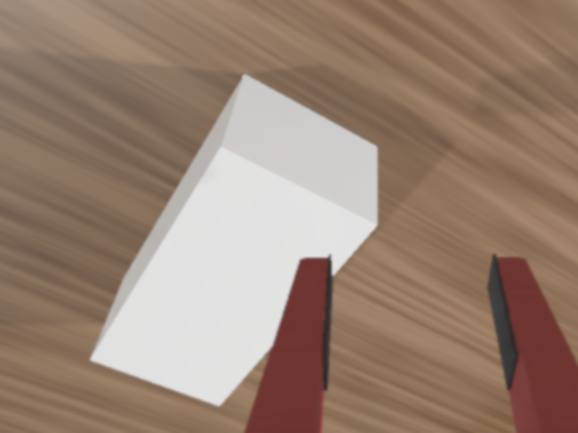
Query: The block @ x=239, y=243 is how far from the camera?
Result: 18.1 cm.
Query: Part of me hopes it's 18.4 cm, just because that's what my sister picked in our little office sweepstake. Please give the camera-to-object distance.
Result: 18.1 cm.
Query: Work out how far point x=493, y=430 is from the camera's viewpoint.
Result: 28.8 cm.
